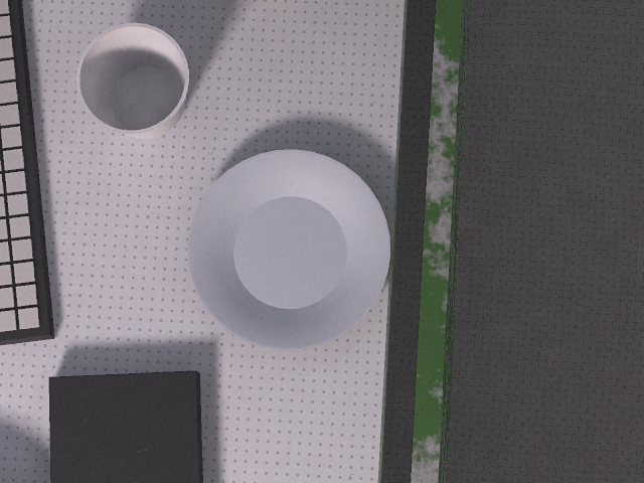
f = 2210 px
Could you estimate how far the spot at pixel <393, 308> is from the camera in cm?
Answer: about 250 centimetres
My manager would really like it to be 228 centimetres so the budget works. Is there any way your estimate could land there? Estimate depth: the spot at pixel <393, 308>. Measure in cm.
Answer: about 250 centimetres
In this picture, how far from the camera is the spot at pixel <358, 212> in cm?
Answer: about 181 centimetres
